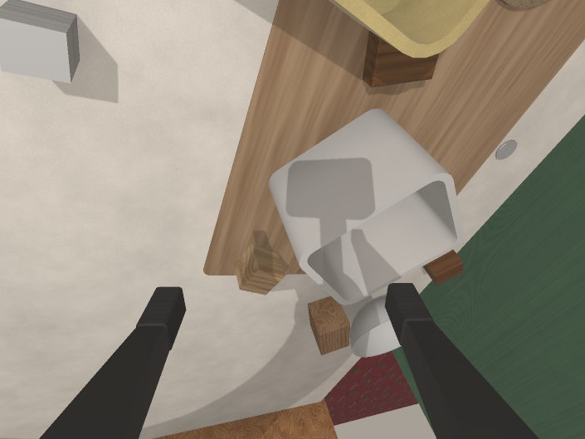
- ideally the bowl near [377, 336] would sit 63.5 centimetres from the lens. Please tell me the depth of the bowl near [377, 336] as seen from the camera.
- 50.1 centimetres.
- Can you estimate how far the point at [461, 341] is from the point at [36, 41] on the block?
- 83.5 centimetres.
